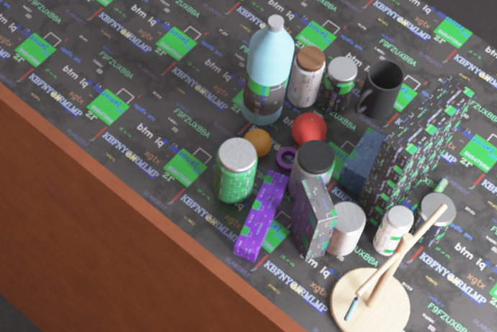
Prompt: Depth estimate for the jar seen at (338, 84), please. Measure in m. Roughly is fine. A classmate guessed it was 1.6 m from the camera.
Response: 2 m

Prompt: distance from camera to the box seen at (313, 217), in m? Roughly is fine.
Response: 1.8 m

